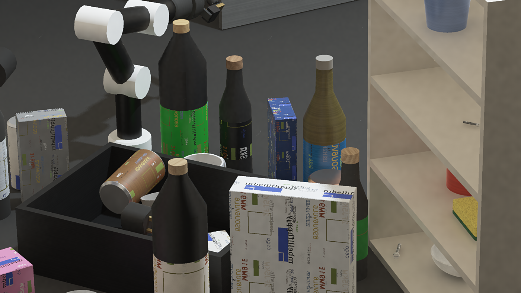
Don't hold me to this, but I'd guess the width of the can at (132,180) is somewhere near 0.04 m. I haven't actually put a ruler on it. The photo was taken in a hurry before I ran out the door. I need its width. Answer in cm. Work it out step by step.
Distance from the camera: about 374.0 cm
Edges: (119, 168), (145, 194)
Size in the image = sqrt((145 - 119)^2 + (194 - 168)^2) = 37 px
Focal length: about 2170 px
True size = distance from the camera * size in the image / focal length = 374.0 * 37 / 2170 = 6.4 cm
